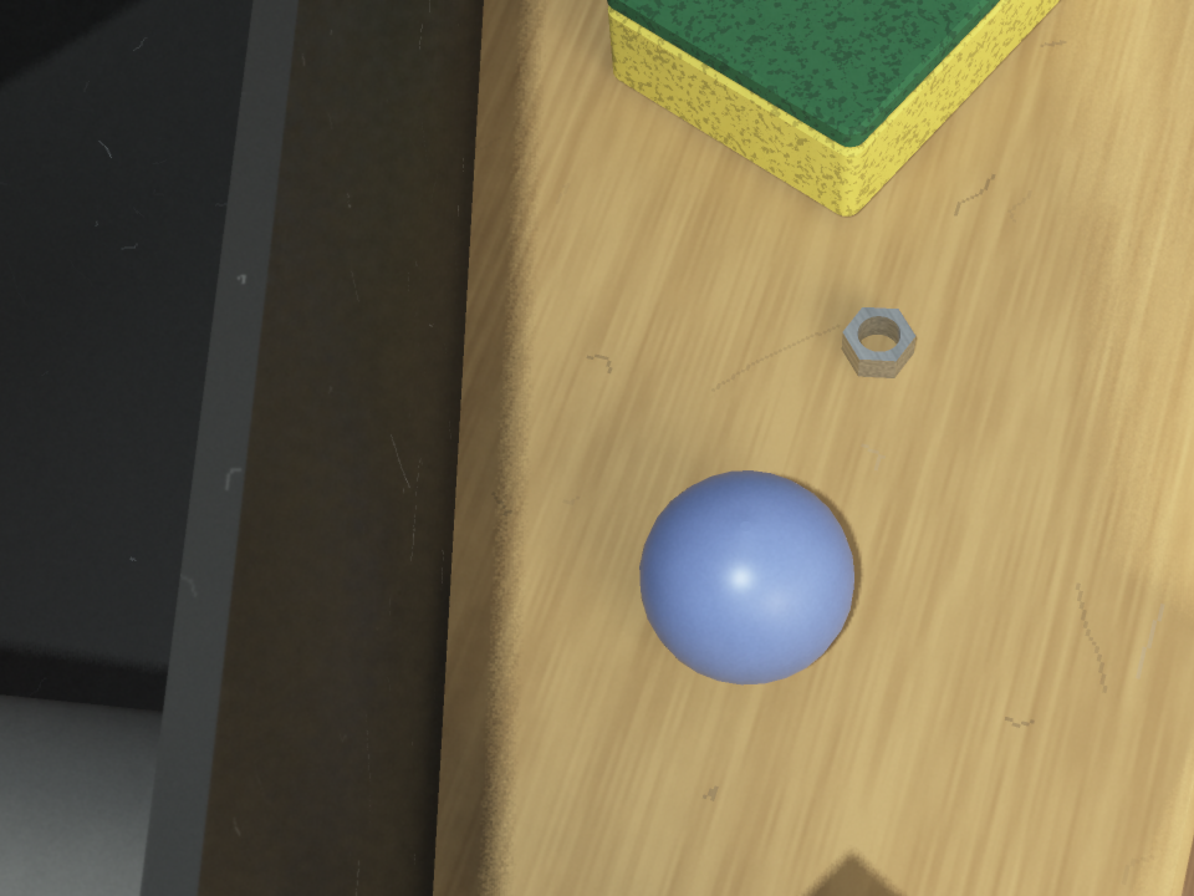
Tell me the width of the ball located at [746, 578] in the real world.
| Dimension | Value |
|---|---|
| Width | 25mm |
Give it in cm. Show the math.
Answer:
True size ≈ 2.5 cm (given)
So the width is 2.5 cm.
